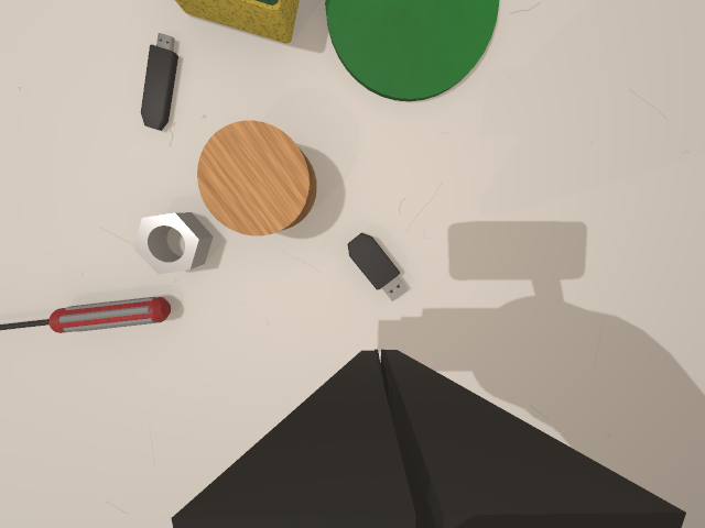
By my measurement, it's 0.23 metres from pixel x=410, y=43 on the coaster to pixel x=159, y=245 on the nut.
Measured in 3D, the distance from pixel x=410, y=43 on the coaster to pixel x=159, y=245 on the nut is 0.23 metres.
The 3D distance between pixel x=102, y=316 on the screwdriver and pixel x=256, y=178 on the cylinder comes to 0.16 metres.
